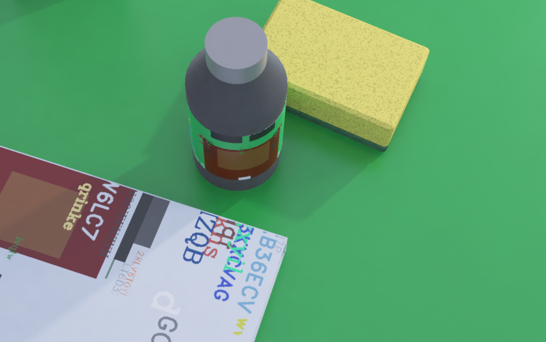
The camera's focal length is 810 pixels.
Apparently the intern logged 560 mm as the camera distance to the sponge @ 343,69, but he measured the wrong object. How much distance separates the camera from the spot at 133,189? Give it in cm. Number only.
45.3

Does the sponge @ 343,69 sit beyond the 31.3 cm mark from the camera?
Yes

